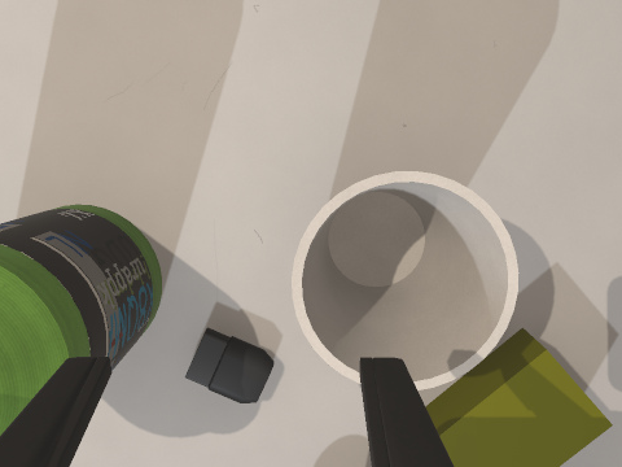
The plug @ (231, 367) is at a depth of 24.2 cm.
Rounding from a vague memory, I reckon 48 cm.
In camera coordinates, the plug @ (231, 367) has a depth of 24.2 cm.
